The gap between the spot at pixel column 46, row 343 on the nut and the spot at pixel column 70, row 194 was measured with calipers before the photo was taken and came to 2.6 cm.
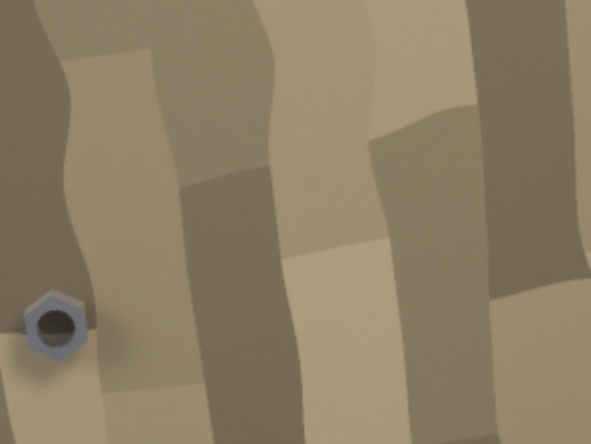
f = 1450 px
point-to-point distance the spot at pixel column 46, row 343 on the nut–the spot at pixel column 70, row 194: 2.6 cm.
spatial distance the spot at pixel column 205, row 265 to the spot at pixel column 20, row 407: 4.1 cm.
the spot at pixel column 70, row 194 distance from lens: 24.6 cm.
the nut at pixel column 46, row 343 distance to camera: 24.6 cm.
